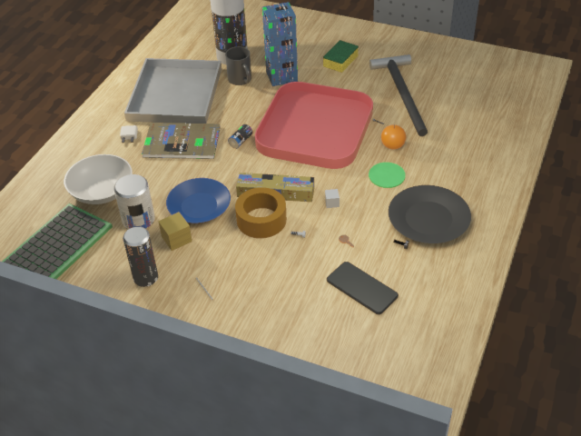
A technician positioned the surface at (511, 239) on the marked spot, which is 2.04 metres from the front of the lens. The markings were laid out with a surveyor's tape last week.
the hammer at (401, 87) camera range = 2.44 metres
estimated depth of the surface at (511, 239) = 2.04 metres
